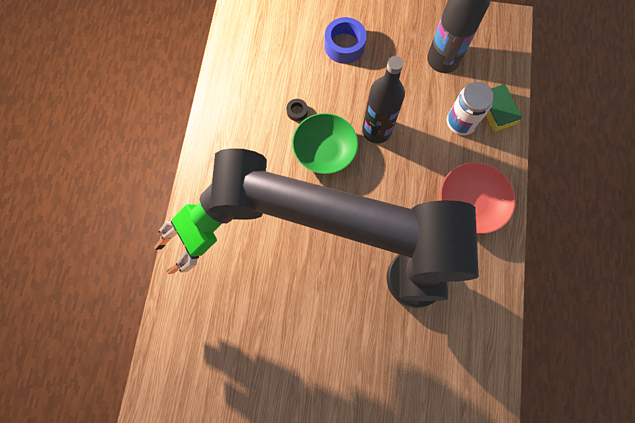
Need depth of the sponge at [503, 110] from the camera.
1251 mm

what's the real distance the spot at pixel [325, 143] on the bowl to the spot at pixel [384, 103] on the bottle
228 mm

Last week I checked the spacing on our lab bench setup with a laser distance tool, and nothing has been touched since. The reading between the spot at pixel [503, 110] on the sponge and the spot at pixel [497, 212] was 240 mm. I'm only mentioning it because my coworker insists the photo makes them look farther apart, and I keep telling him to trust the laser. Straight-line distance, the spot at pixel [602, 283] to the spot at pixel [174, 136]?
1773 mm

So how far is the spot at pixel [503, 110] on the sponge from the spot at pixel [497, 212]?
240 mm

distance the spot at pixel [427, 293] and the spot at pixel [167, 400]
558 mm

